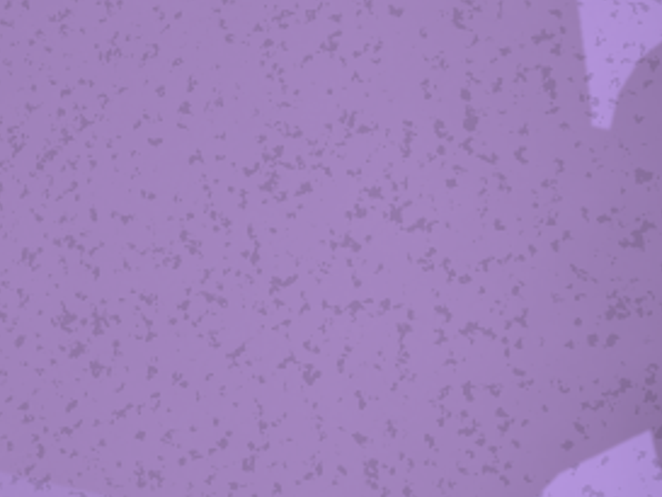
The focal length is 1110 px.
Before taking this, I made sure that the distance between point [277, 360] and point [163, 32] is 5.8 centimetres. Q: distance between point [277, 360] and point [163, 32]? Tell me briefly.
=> The direct distance between point [277, 360] and point [163, 32] works out to 5.8 centimetres.
